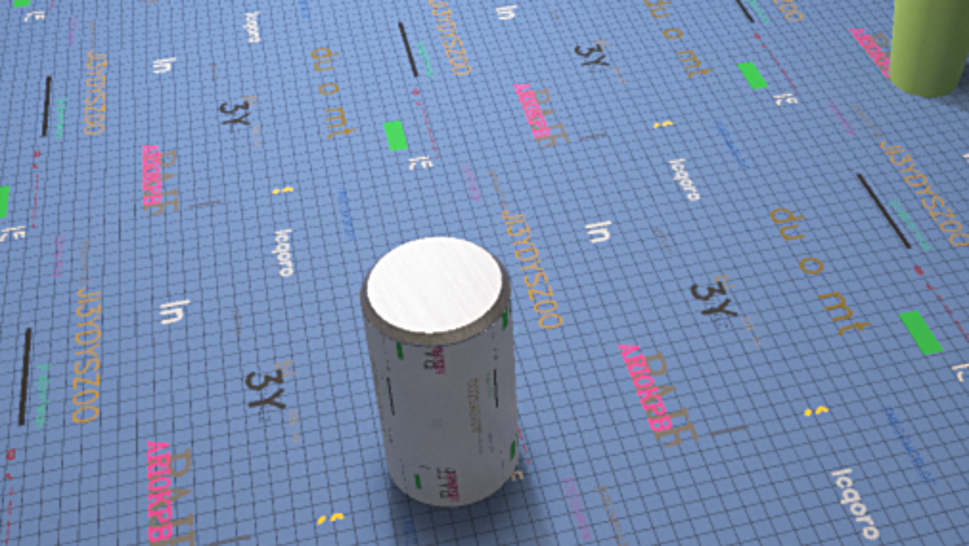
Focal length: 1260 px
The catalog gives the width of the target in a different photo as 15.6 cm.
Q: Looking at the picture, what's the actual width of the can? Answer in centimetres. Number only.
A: 6.3
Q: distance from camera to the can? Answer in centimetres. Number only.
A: 53.6
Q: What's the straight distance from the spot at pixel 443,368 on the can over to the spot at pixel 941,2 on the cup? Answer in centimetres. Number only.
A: 43.3
